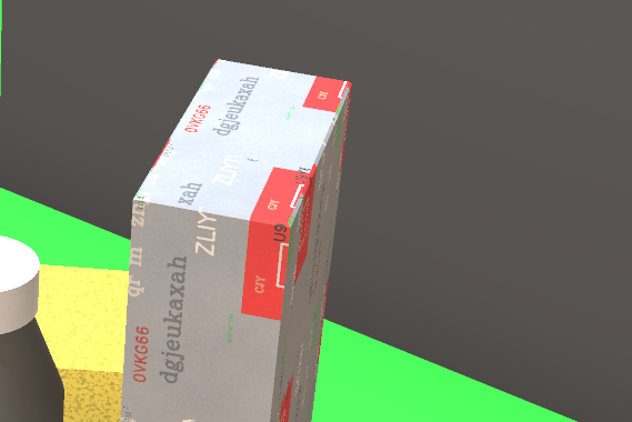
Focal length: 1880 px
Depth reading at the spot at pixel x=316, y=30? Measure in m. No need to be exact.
around 0.68 m
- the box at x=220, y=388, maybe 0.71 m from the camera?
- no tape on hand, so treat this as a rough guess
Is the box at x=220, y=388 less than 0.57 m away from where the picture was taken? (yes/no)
yes
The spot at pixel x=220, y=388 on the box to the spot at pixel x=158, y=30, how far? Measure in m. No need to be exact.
around 0.28 m
